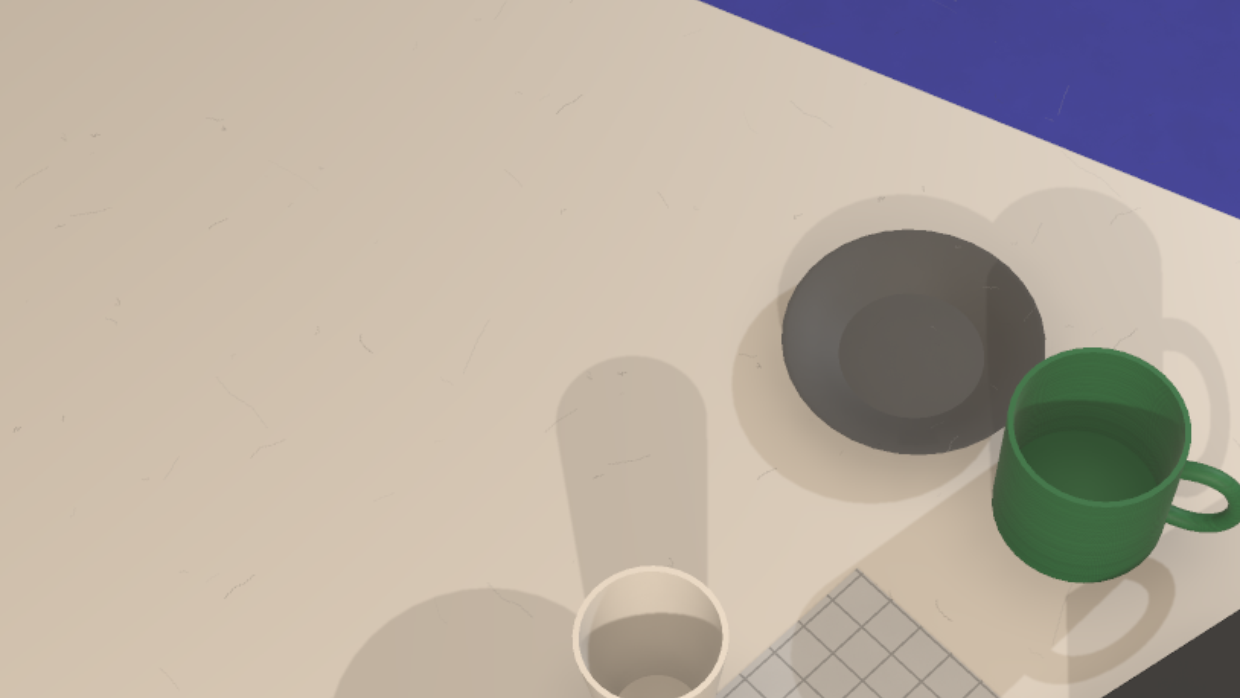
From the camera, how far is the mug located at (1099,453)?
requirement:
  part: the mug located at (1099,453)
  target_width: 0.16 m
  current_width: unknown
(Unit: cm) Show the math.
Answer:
True span ~ 10.9 cm
Endpoints: (992, 506), (1189, 420)
Apparent span = sqrt((1189 - 992)**2 + (506 - 420)**2) = 215 px
Focal length ~ 2410 px
Depth = focal length * true span / apparent span = 2410 * 10.9 / 215 = 122.2 cm
